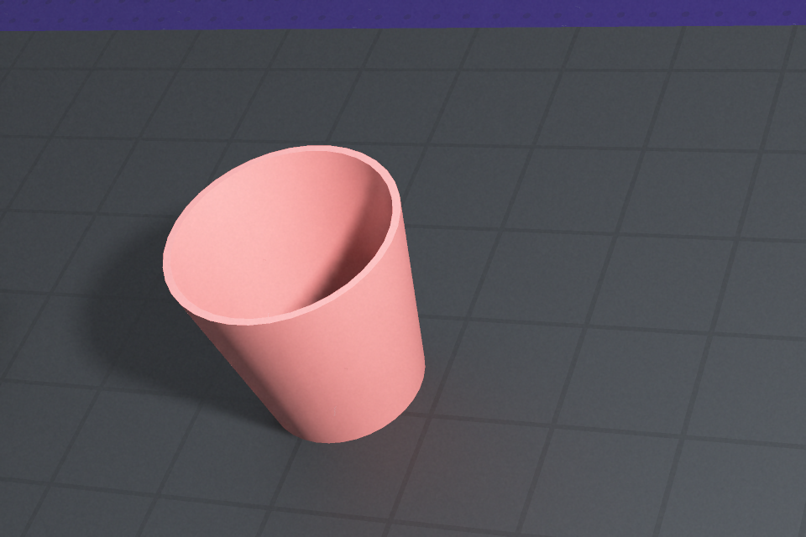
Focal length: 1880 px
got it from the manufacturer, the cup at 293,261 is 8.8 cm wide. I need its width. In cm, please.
Using the given value, 8.8 cm.
